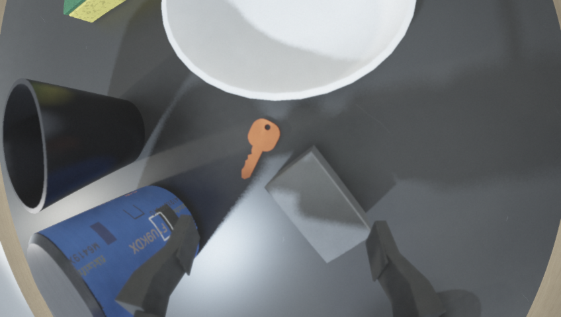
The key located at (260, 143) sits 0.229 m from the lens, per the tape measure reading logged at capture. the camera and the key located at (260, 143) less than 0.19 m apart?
no

